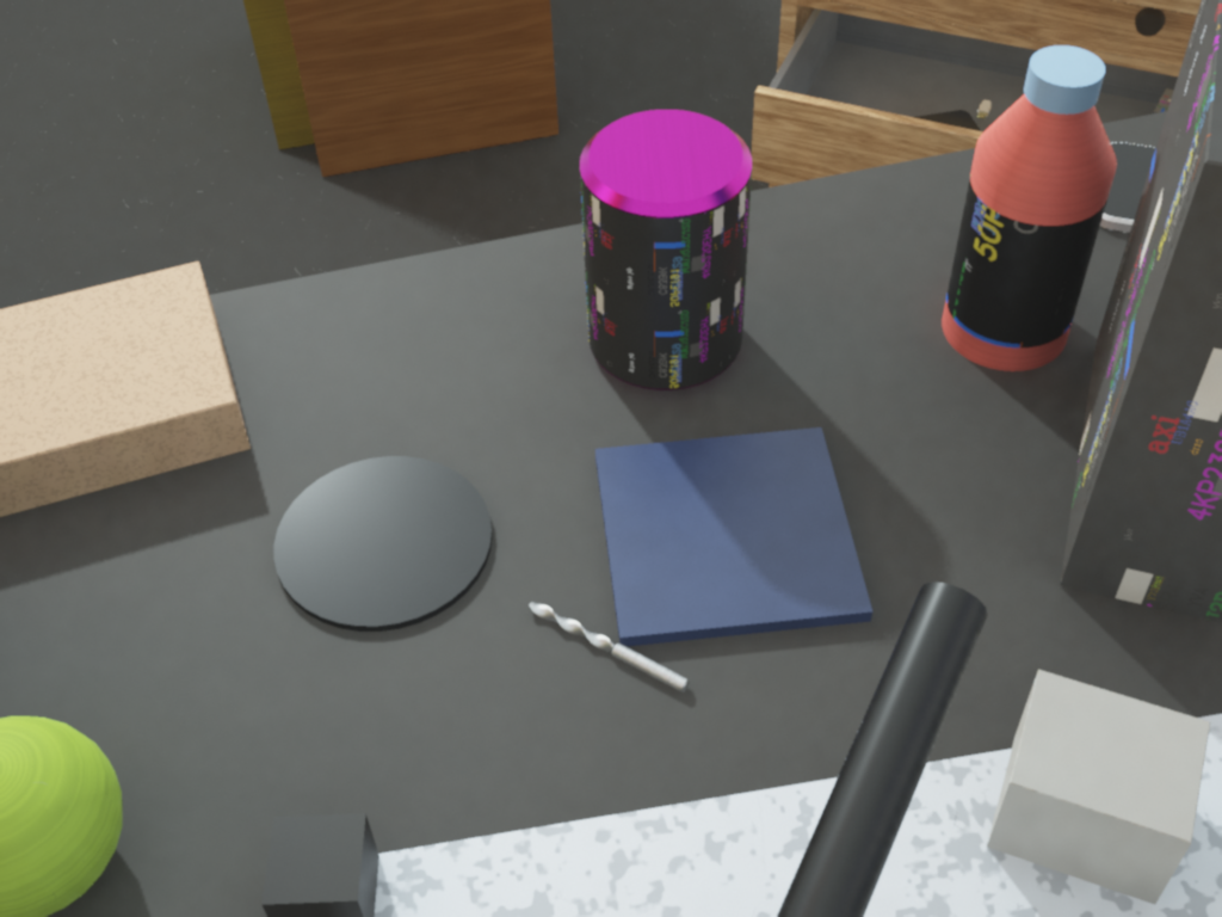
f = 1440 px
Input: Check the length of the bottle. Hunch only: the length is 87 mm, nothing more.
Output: 151 mm
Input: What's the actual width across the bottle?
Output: 58 mm
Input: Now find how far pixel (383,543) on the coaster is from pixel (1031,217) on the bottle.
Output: 308 mm
